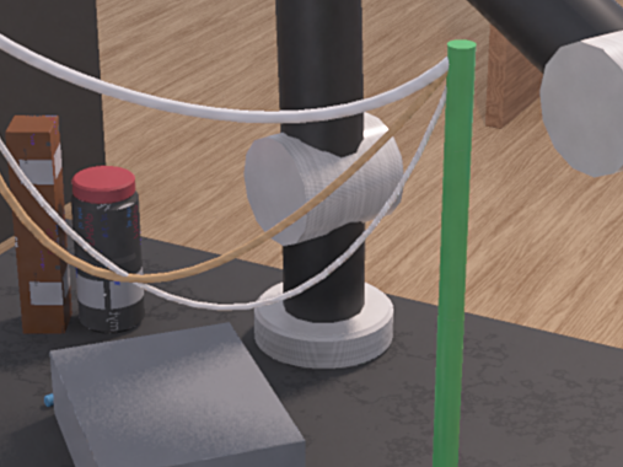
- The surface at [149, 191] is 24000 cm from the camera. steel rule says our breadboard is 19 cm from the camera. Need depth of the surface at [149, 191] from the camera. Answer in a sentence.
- That 24000 cm doesn't fit this picture. I'd estimate 405 cm.
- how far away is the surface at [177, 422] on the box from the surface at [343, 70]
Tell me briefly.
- About 33 cm, straight-line.
